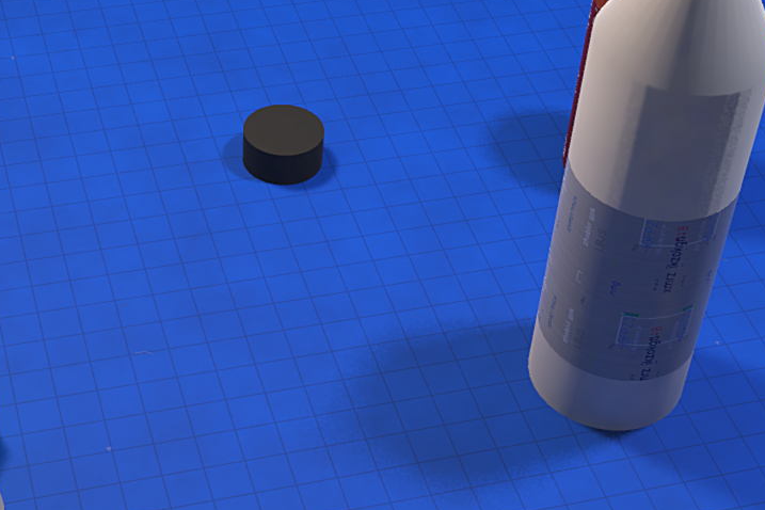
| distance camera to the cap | 108 cm |
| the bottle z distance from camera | 82 cm |
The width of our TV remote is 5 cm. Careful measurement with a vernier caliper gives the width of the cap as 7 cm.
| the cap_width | 7 cm |
